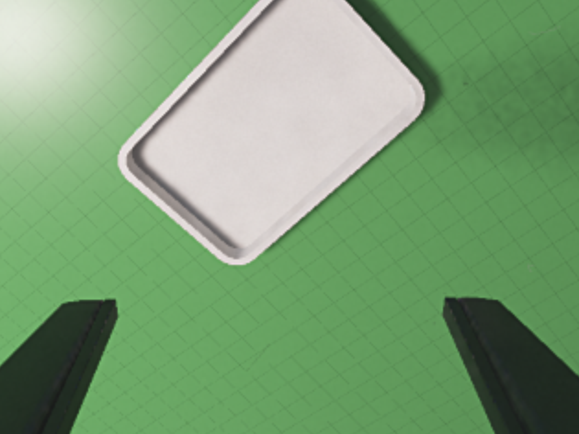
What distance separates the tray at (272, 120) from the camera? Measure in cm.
21.9 cm.
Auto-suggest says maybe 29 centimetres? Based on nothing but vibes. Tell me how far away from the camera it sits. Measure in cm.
21.9 cm.
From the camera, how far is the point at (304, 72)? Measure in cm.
21 cm.
